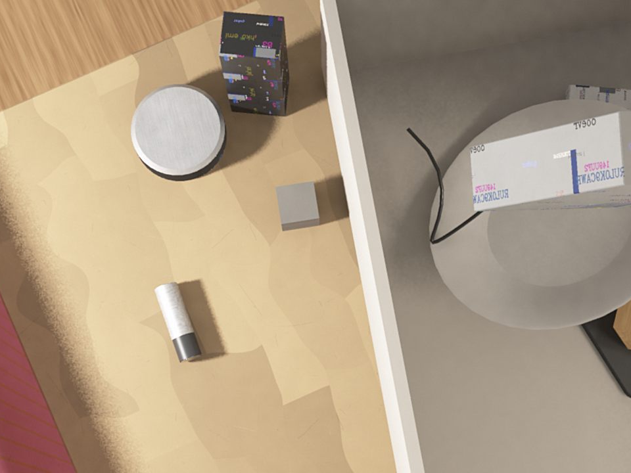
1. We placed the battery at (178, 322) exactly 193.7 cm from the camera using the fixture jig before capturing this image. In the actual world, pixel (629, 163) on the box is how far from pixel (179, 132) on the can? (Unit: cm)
63
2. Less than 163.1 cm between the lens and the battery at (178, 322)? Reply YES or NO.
NO
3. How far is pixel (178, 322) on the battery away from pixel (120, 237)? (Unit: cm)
12.7
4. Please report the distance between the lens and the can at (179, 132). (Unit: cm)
196
